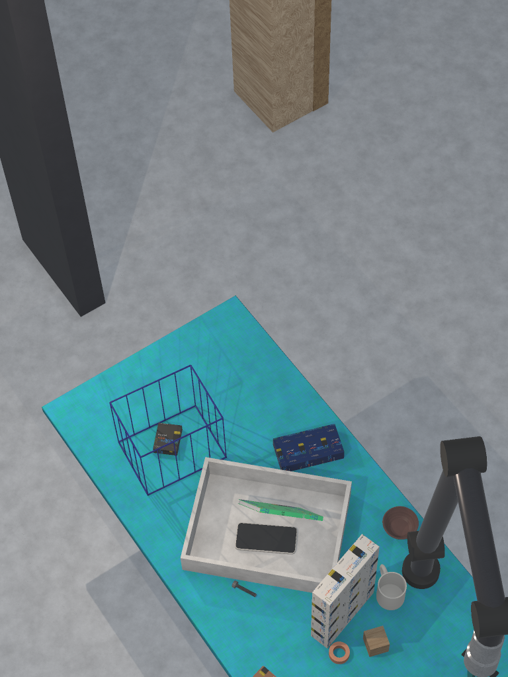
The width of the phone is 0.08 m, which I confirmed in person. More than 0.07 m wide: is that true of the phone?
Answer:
yes
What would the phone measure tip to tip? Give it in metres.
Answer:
0.17
